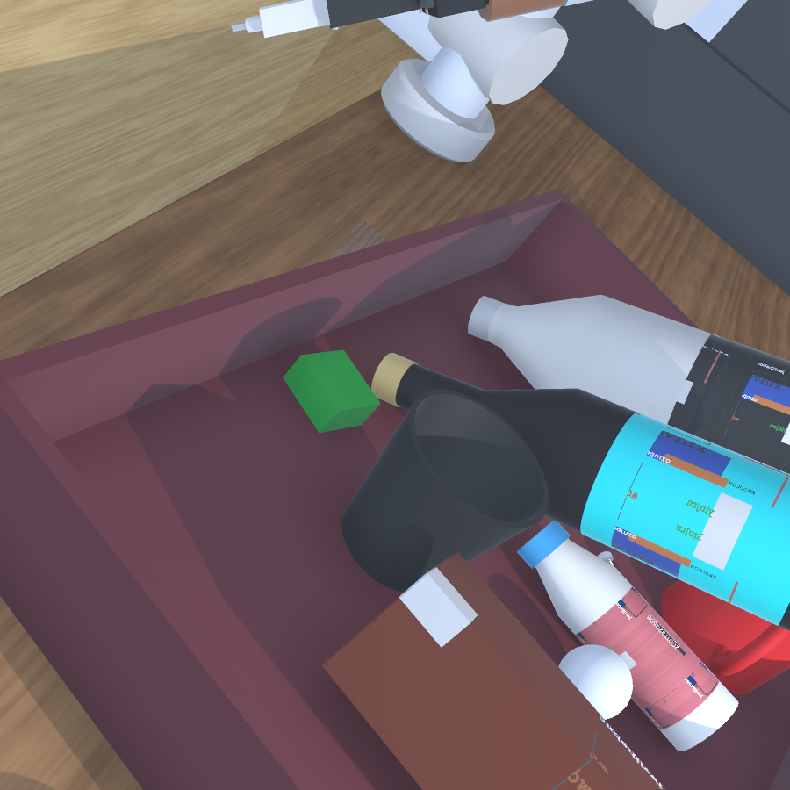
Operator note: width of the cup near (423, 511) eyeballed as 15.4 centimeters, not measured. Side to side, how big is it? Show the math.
Distance from the camera ≈ 56.1 cm
Edge pixels: (398, 426), (473, 559)
Size in pixels = √((473 - 398)² + (559 - 426)²) = 153 px
Focal length ≈ 1110 px
Real size = distance from the camera × size in pixels / focal length = 56.1 × 153 / 1110 = 7.7 cm
